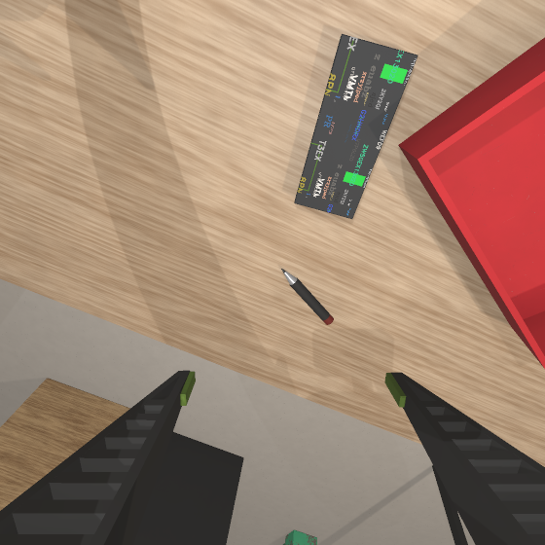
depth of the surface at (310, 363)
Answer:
47.8cm
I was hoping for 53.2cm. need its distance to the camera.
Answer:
47.8cm
